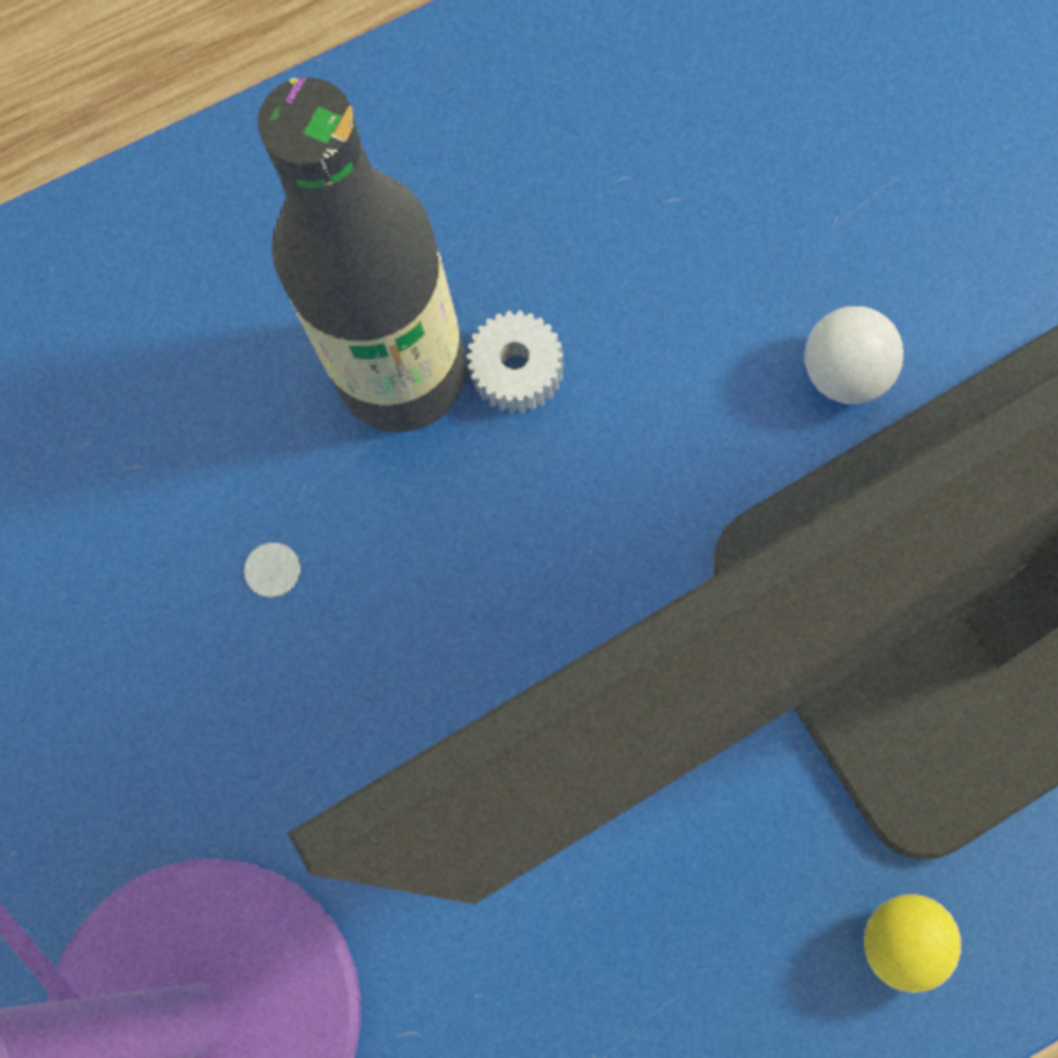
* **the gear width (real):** 0.04 m
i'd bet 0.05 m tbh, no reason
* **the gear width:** 0.04 m
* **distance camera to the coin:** 0.7 m
